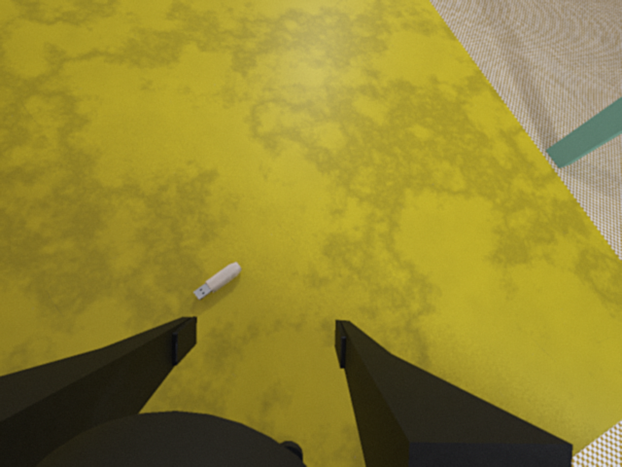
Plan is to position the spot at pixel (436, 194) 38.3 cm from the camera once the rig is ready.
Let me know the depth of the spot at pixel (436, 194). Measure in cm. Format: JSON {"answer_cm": 33.7}
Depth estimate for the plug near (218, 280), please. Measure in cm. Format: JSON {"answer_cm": 25.2}
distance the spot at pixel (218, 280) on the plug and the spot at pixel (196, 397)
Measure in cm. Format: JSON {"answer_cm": 8.9}
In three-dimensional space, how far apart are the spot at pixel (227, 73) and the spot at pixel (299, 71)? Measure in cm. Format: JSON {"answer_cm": 8.7}
